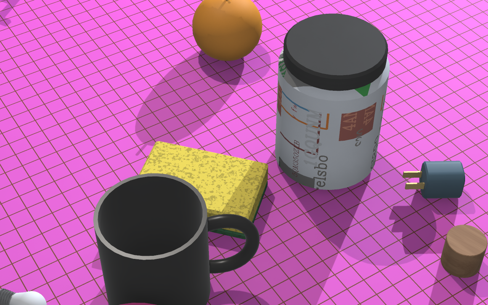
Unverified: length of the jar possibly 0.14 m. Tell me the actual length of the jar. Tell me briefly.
Maybe 0.141 m.

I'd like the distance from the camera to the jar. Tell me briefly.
The depth is 0.643 m.

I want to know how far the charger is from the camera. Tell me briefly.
About 0.694 m from the camera.

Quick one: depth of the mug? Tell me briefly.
The camera is 0.656 m from the mug.

